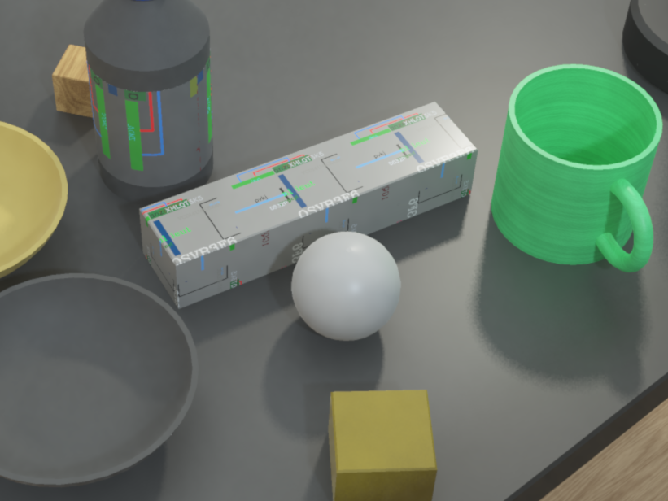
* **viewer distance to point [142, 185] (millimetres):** 788
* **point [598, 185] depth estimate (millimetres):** 737
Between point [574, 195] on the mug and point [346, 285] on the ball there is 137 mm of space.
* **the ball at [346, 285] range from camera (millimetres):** 702
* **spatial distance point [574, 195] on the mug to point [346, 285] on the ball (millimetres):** 137
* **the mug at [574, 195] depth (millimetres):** 745
